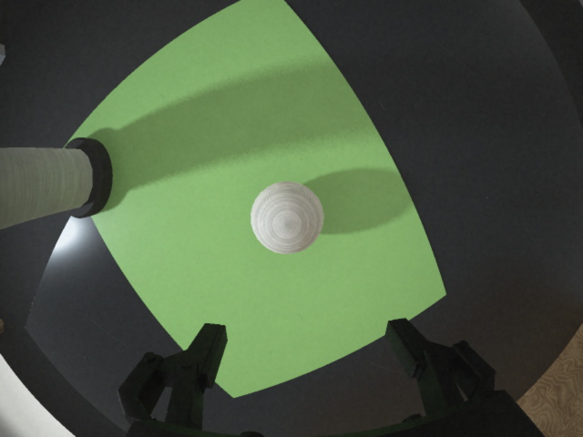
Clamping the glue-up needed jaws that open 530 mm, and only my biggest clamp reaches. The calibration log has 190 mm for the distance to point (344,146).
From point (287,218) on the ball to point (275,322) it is 124 mm.
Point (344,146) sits 190 mm from the camera.
